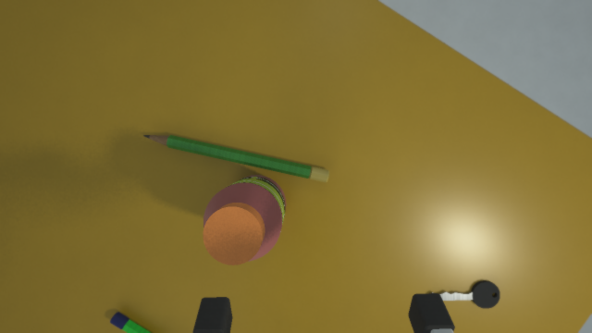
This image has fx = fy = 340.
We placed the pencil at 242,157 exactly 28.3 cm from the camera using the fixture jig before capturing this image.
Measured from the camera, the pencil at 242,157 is 28.3 cm away.
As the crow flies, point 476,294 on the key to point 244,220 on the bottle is 22.6 cm.
